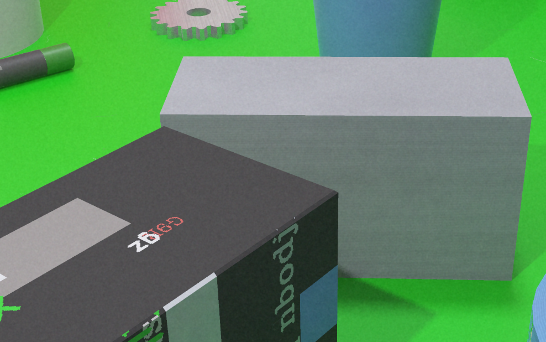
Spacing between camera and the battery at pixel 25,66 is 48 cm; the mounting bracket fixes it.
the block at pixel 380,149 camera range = 29.9 cm.
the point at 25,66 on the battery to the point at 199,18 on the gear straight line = 11.4 cm.
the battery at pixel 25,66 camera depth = 48 cm.
